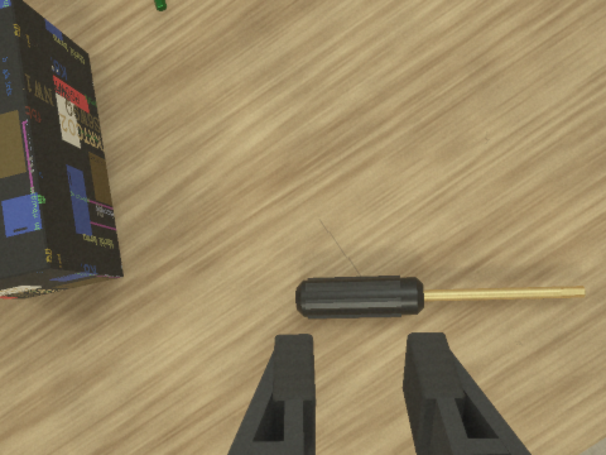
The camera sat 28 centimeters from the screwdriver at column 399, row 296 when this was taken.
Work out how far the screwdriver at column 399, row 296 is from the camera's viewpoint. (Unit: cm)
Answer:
From what you told me, 28 centimeters.
